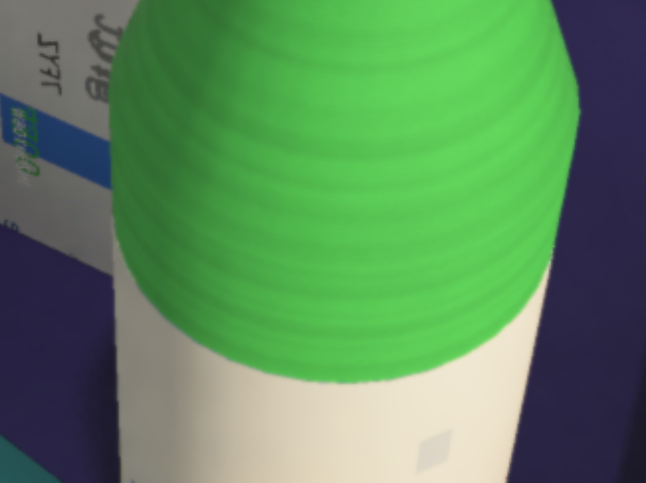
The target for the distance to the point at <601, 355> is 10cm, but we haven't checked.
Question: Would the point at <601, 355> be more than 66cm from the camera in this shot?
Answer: No

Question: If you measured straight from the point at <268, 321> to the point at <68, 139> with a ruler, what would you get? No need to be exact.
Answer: Close to 15cm.

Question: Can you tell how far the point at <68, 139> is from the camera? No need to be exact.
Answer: Roughly 40cm from the viewpoint.

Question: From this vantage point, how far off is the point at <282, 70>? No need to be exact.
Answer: It's about 24cm away.

